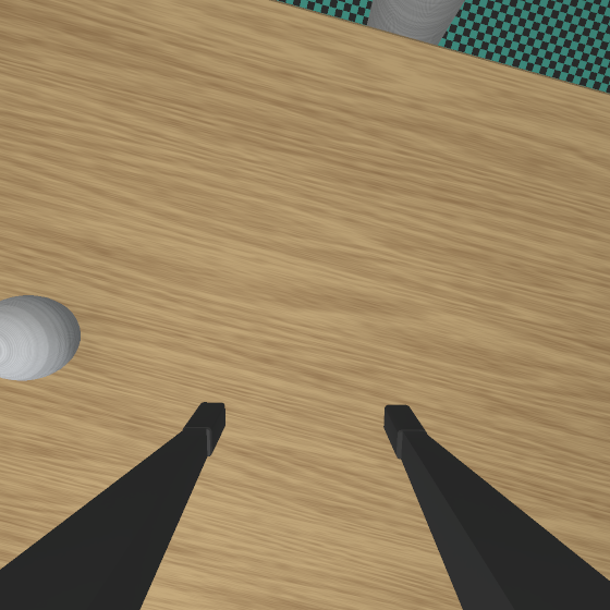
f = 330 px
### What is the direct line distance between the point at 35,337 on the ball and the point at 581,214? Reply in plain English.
Straight-line distance, the point at 35,337 on the ball to the point at 581,214: 10.9 inches.

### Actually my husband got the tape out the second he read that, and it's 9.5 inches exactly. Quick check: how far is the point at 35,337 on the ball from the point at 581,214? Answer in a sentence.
From the point at 35,337 on the ball to the point at 581,214 it is 9.5 inches.

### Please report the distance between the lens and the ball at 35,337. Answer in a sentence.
The distance from the camera to the ball at 35,337 is 5.2 inches.

